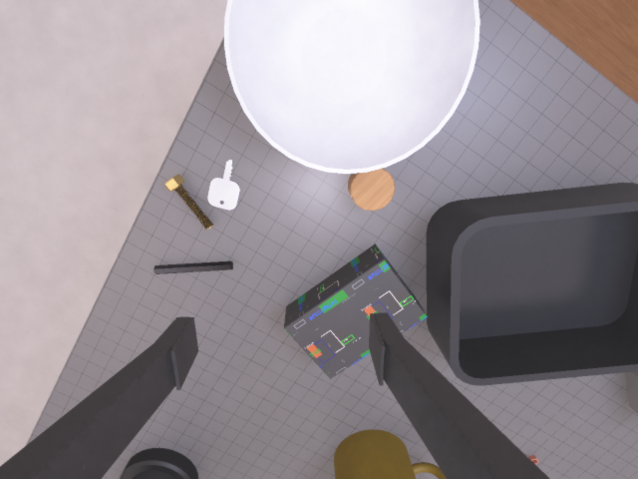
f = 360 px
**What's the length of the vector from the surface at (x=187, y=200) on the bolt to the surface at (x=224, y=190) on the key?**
3.4 cm

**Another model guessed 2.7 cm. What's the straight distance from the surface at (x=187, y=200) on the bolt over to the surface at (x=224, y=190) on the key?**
3.4 cm

